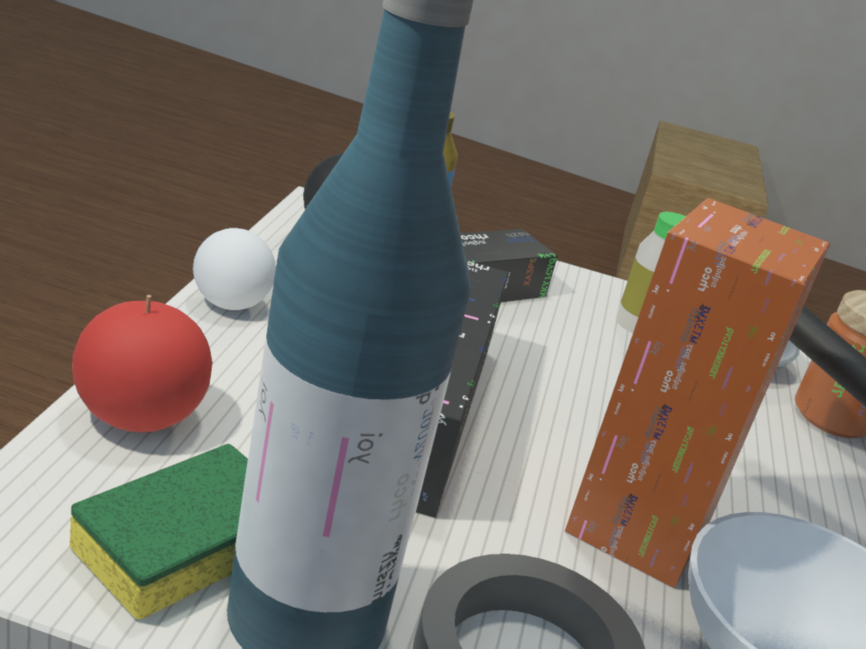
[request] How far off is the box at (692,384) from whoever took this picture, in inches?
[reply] 19.8 inches
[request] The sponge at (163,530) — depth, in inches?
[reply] 18.5 inches
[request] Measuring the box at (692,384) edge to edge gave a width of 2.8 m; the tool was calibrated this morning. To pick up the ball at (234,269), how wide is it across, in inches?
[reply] 2.2 inches
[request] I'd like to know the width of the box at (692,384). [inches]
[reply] 2.8 m can't be right. It looks like about 2.8 inches.
